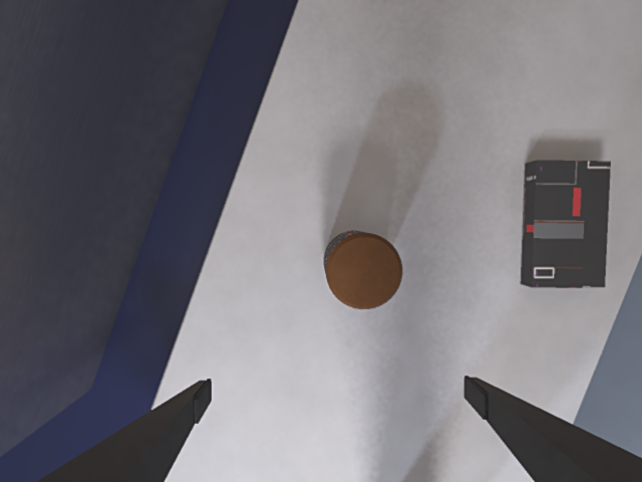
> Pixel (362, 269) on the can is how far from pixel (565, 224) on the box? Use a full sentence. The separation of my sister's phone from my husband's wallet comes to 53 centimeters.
Taking depth into account, pixel (565, 224) on the box and pixel (362, 269) on the can are 26.3 centimeters apart.
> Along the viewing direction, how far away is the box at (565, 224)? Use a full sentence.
Measured from the camera, the box at (565, 224) is 46 centimeters away.
